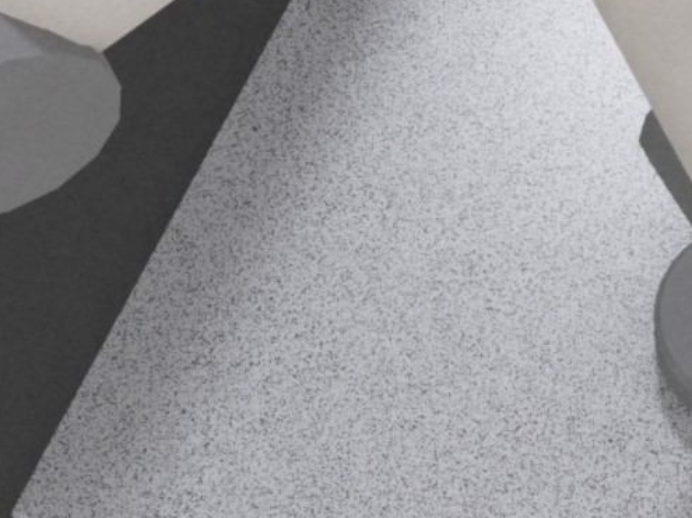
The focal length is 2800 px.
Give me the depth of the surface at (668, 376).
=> roughly 1591 millimeters
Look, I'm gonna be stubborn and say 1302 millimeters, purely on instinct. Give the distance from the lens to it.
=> roughly 1591 millimeters
